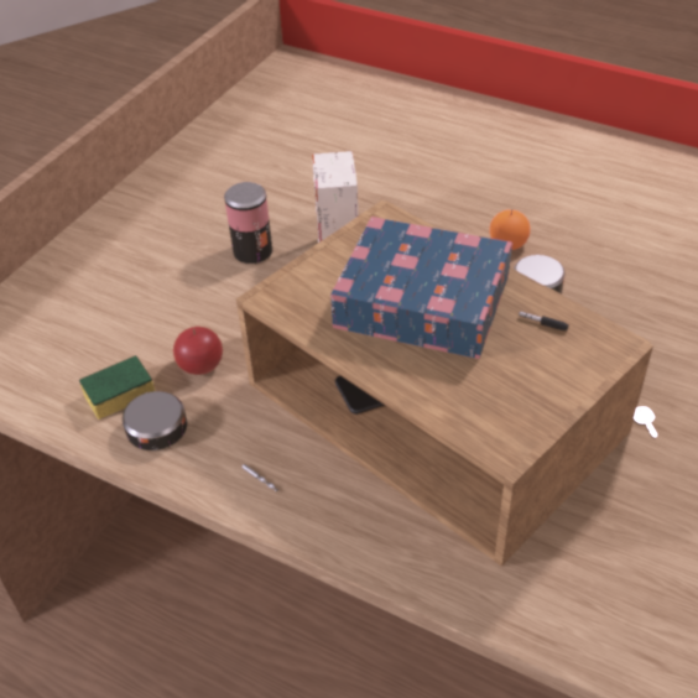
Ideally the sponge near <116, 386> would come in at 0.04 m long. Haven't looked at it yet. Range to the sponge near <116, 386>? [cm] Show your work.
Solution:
Actual size ≈ 9.0 cm
Edge pixels: (87, 400), (147, 373)
Size in the image = sqrt((147 - 87)^2 + (400 - 373)^2) = 66 px
Focal length ≈ 980 px
Depth = focal length * actual size / size in the image = 980 * 9.0 / 66 = 133.6 cm
